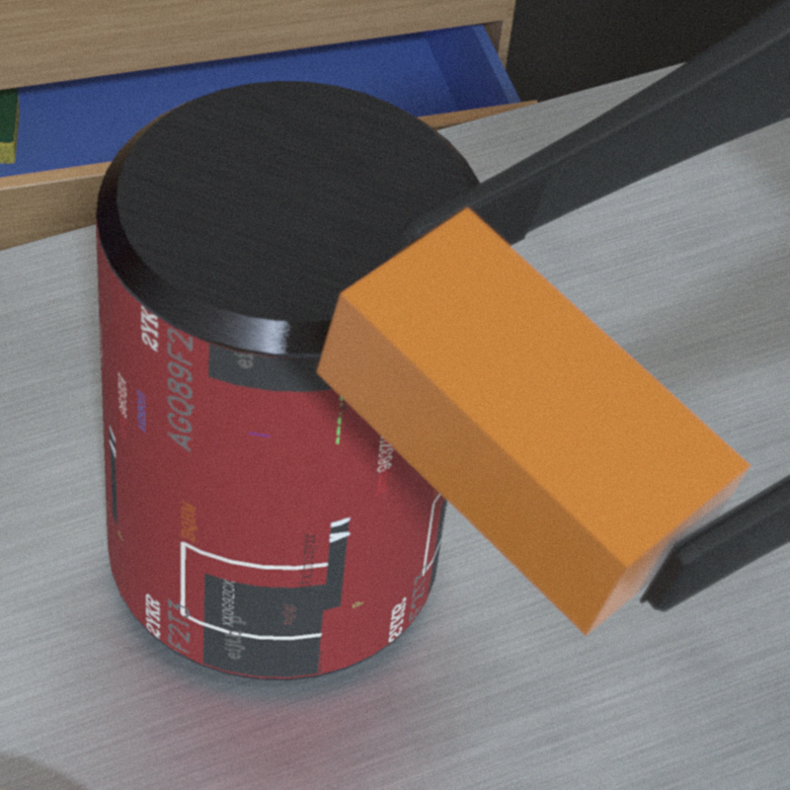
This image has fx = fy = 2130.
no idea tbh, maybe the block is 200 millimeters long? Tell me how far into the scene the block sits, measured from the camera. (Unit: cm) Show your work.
Actual size ~ 5.5 cm
Edges: (379, 267), (669, 551)
Apparent size = sqrt((669 - 379)**2 + (551 - 267)**2) = 406 px
Distance = focal length * actual size / apparent size = 2130 * 5.5 / 406 = 28.9 cm
